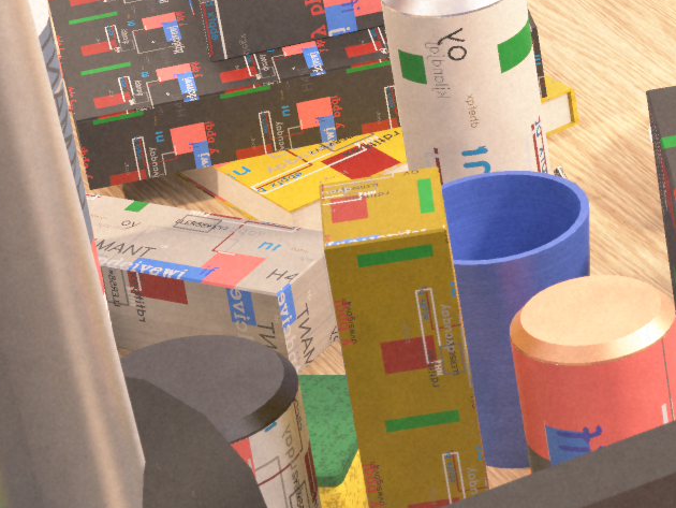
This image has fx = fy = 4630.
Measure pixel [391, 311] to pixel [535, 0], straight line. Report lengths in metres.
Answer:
Roughly 0.55 m
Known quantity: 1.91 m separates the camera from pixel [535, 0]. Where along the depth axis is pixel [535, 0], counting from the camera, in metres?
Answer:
1.91 m
